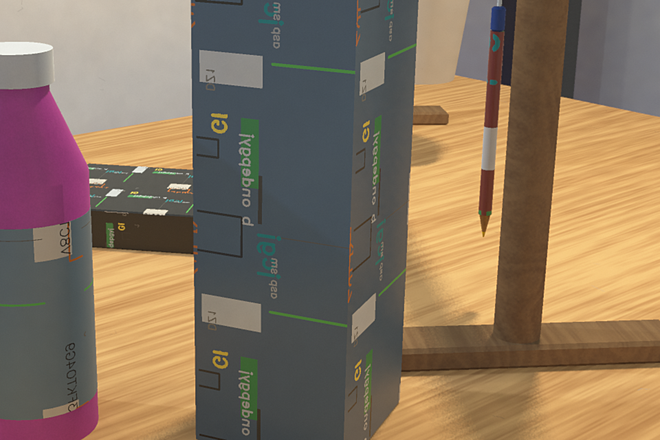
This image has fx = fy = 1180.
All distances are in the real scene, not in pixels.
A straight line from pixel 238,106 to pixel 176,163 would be 0.475 m long.
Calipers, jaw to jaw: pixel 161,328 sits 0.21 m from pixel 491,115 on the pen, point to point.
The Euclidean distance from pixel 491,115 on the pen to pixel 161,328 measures 0.21 m.
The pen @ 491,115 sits 0.635 m from the camera.
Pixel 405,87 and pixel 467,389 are 0.159 m apart.
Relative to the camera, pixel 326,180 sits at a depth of 0.455 m.
